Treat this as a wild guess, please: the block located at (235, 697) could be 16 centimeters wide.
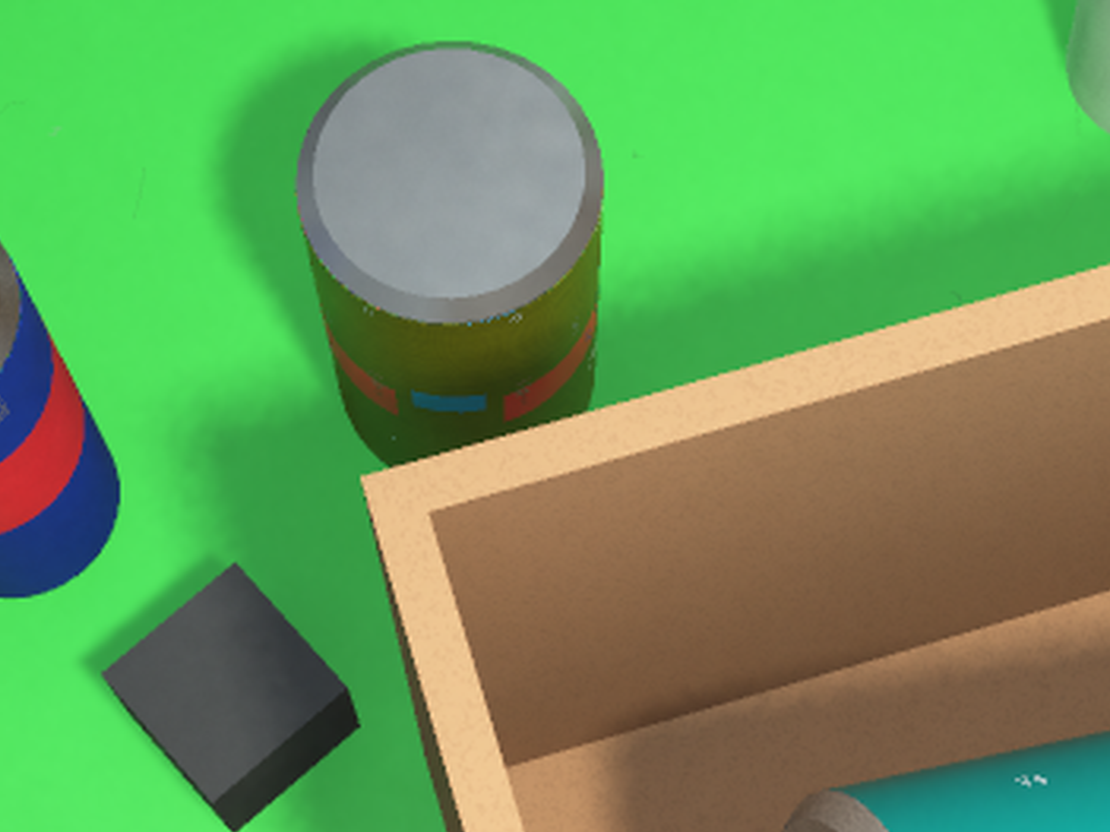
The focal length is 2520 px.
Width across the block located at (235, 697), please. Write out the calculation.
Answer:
Depth ≈ 58.8 cm
Edges: (165, 756), (302, 638)
Size in pixels = √((302 − 165)² + (756 − 638)²) = 181 px
Actual size = depth × size in pixels ÷ focal length = 58.8 × 181 ÷ 2520 = 4.2 cm
